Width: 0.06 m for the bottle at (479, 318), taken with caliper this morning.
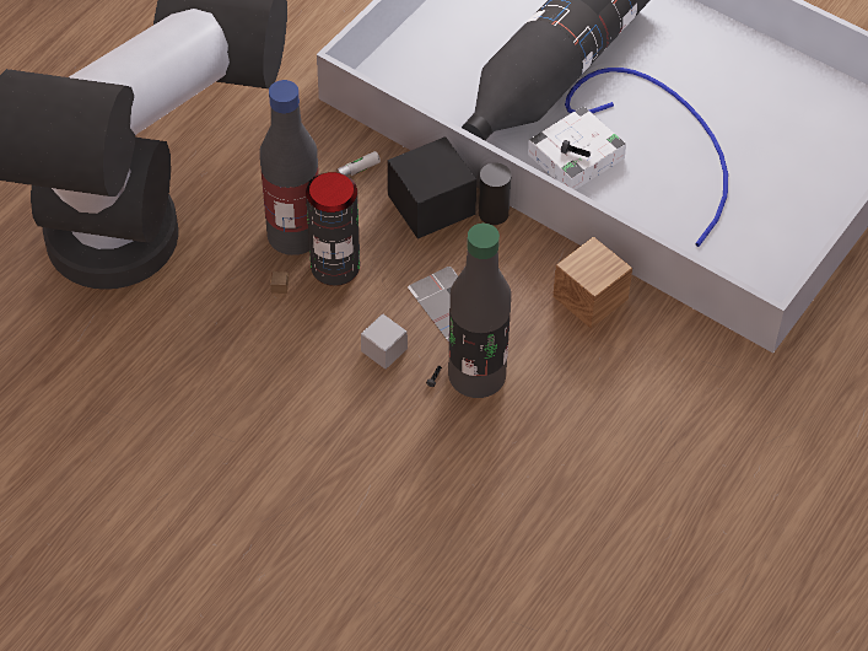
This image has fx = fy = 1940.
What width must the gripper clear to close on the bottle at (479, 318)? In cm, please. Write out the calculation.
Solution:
Real size ≈ 6.0 cm (as stated)
Answer: 6.0 cm
